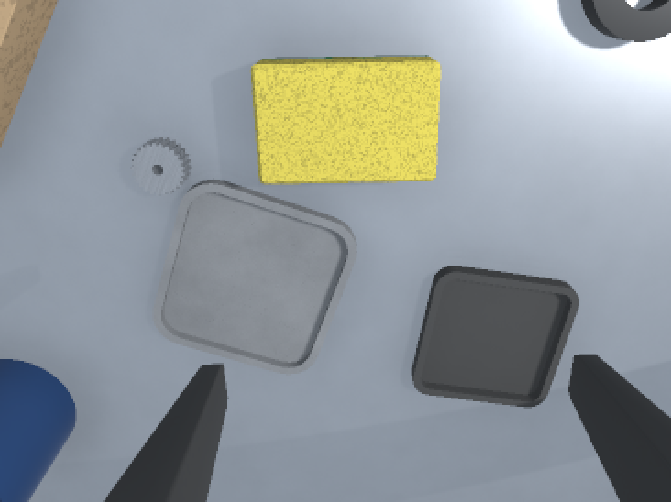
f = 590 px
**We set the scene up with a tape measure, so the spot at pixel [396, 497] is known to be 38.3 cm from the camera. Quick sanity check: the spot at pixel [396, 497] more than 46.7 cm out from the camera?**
No.

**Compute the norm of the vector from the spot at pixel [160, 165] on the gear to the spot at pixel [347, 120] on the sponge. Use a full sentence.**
The distance from the spot at pixel [160, 165] on the gear to the spot at pixel [347, 120] on the sponge is 10.1 cm.

